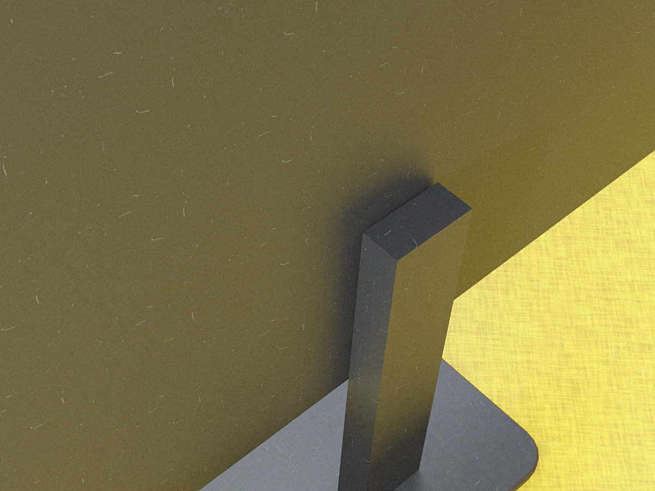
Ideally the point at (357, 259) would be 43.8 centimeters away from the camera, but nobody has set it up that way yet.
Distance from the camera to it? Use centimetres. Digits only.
58.3
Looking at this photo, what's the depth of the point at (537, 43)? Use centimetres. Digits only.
57.9
